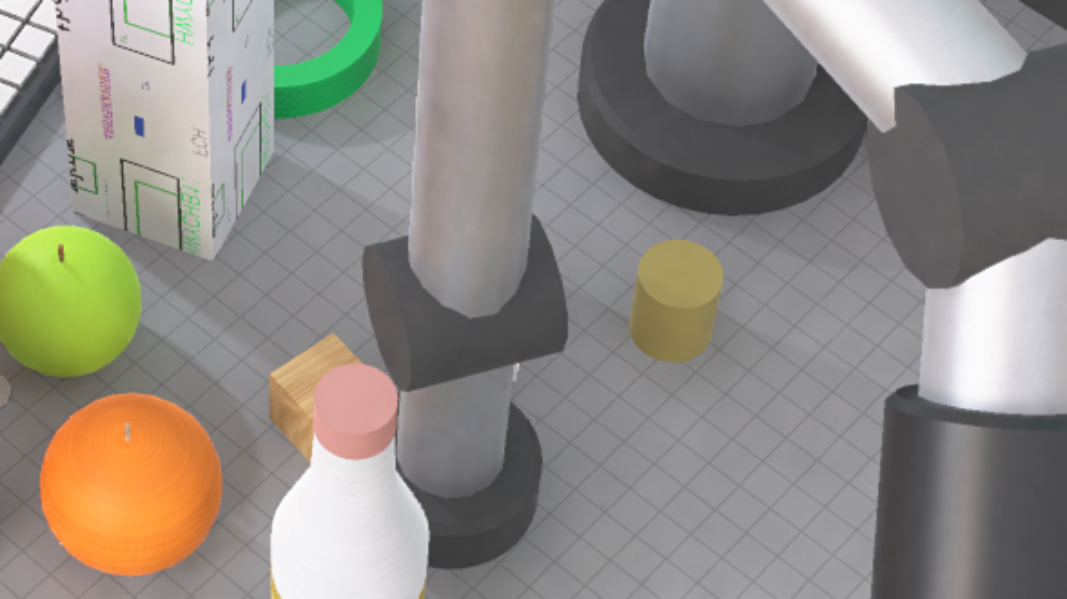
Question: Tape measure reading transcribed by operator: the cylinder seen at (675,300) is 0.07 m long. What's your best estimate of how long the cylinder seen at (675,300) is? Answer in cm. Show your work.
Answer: Physical size = 7.0 cm, as given
There's nothing to calculate: the length is 7.0 cm.
